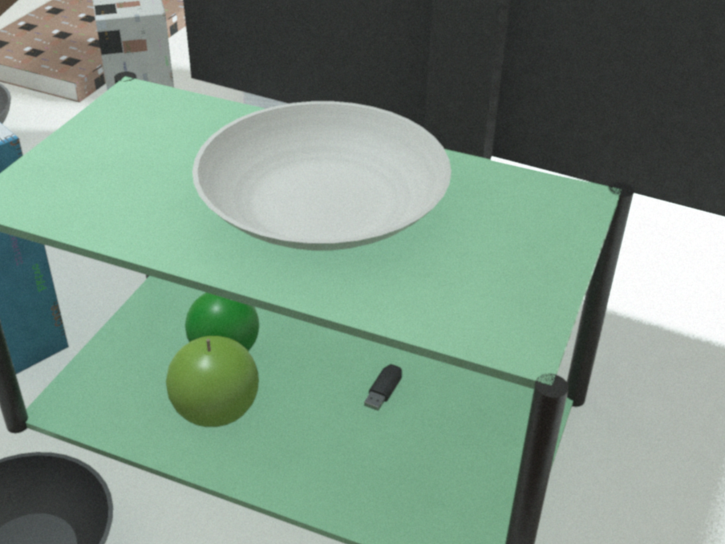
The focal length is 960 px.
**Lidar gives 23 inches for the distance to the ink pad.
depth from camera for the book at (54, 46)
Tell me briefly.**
About 44.2 inches.

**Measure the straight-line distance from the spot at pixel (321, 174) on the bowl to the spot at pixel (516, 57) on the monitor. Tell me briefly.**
approx 9.7 inches

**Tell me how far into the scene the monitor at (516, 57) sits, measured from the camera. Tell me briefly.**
Maybe 30.5 inches.

